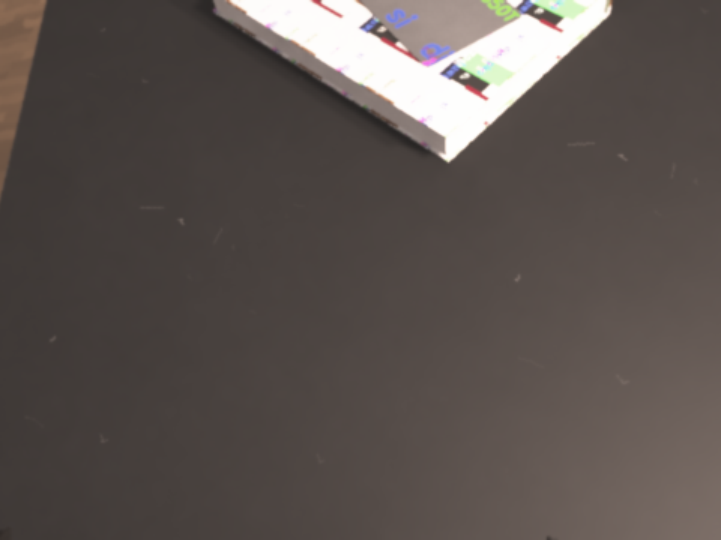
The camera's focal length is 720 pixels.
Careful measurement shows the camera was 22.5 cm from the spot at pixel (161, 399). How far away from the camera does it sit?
22.5 cm
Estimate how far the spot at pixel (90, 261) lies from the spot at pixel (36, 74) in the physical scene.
11.2 cm
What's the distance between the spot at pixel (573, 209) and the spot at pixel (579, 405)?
6.9 cm
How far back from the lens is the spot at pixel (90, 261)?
25.7 cm
